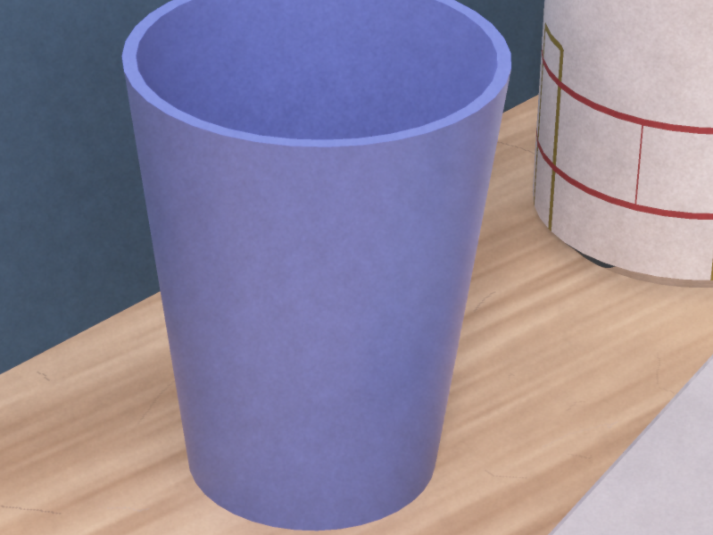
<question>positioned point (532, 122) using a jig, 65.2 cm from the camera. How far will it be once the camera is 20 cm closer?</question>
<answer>45.2 cm</answer>
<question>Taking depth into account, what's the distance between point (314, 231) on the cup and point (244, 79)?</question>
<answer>roughly 6.4 cm</answer>
